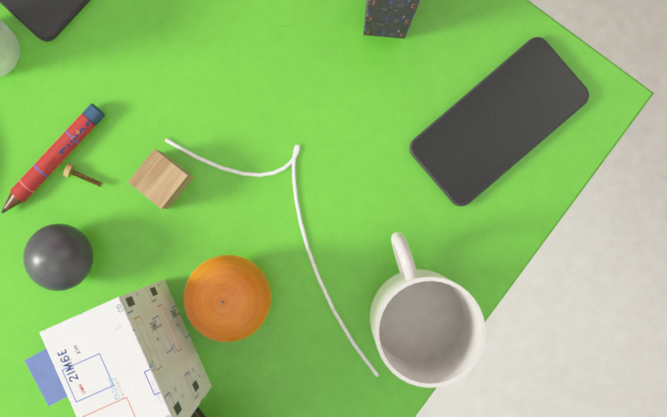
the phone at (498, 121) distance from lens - 77 centimetres
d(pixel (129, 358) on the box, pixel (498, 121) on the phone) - 37 centimetres
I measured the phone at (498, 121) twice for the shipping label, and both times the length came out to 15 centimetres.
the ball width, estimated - 5 centimetres
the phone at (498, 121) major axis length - 15 centimetres
